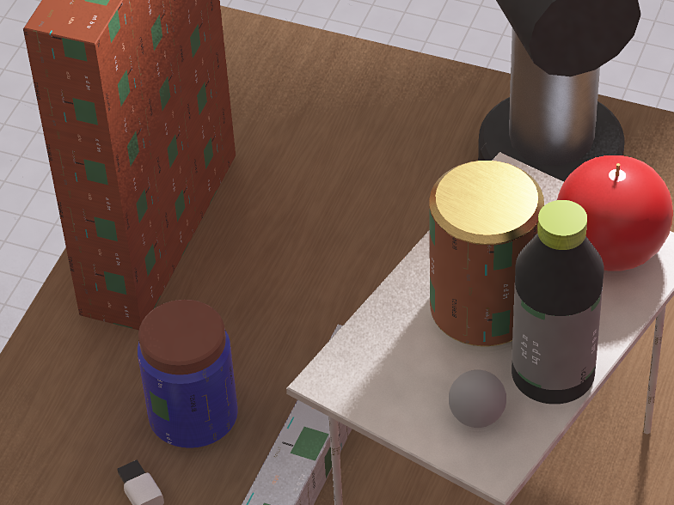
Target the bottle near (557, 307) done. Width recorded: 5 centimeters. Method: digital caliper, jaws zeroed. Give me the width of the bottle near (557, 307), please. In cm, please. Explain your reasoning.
Actual size = 5.0 cm (given)
Answer: 5.0 cm
